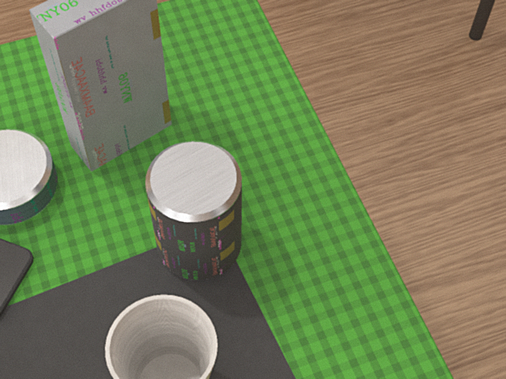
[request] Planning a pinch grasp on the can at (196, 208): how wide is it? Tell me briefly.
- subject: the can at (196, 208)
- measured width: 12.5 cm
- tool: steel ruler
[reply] You said it's 12.5 cm.
